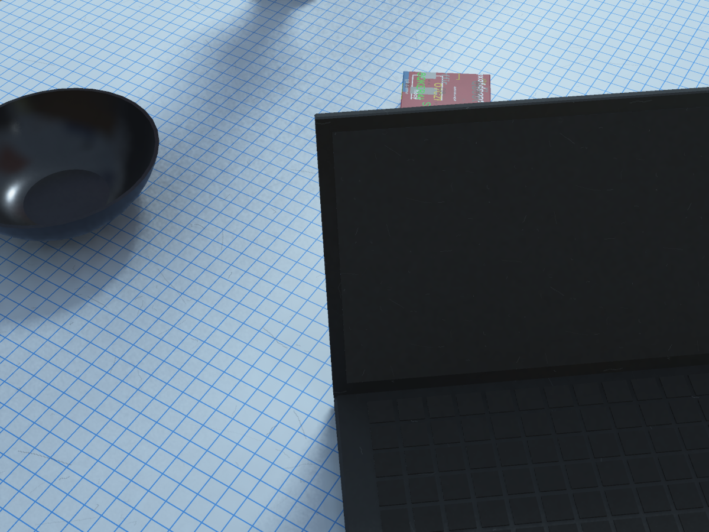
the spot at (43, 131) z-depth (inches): 29.9
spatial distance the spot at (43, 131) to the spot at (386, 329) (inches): 14.4
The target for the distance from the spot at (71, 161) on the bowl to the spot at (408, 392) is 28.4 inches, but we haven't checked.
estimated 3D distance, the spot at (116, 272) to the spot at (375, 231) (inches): 9.4
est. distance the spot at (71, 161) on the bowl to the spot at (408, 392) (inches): 14.1
